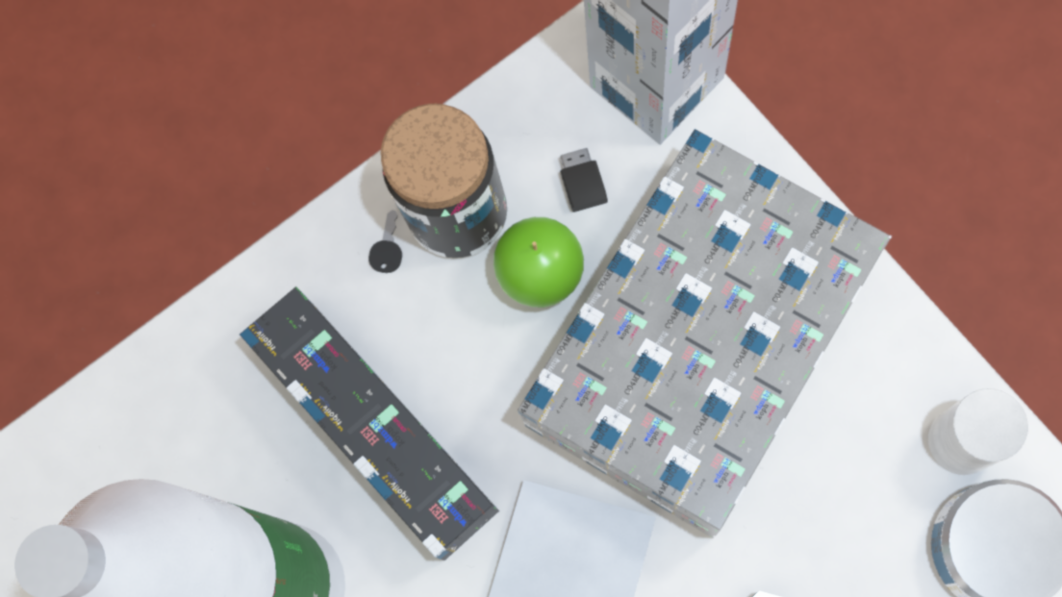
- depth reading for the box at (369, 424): 752 mm.
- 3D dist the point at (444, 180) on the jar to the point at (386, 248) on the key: 120 mm.
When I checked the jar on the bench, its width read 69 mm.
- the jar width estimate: 69 mm.
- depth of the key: 813 mm.
